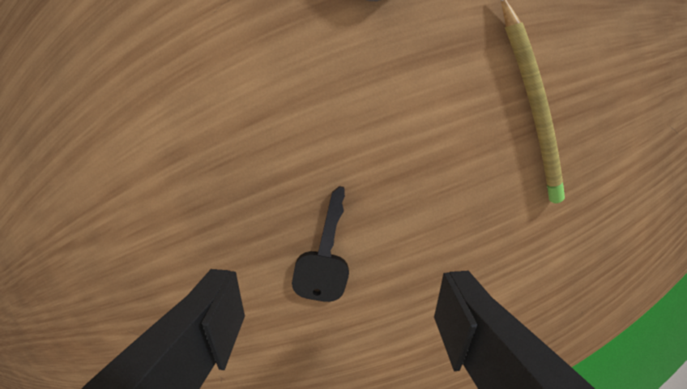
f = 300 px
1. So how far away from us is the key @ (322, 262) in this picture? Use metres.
That's 0.127 meters.
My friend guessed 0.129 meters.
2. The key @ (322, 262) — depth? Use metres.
It's about 0.127 meters away.
